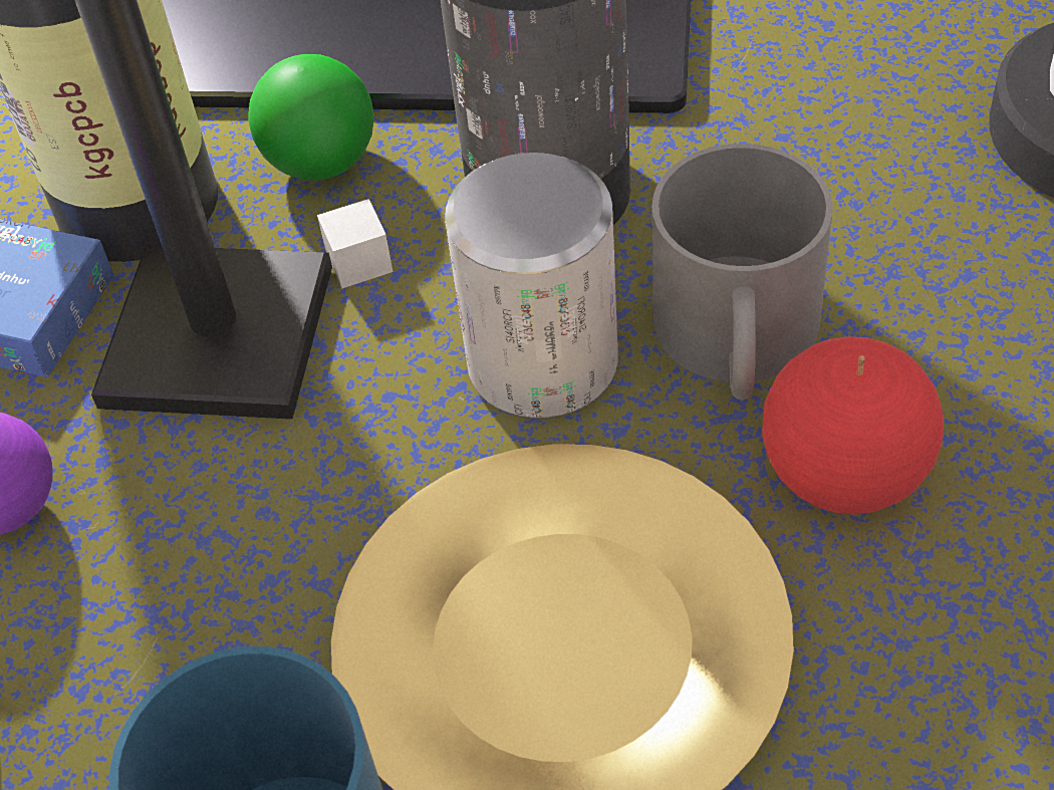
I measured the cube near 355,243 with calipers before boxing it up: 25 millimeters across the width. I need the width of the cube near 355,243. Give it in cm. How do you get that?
True span = 2.5 cm (given)
So the width is 2.5 cm.
